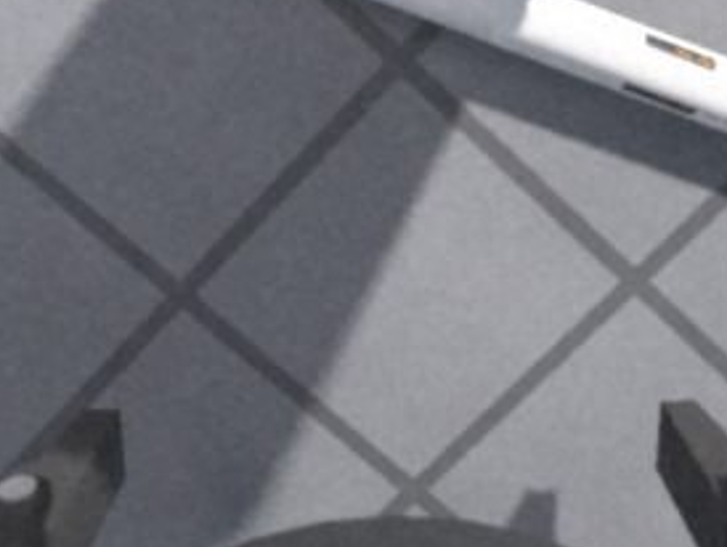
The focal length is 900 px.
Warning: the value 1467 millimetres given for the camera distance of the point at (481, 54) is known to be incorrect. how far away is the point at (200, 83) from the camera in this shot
146 millimetres
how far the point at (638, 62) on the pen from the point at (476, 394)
65 millimetres
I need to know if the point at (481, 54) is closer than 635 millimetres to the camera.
Yes
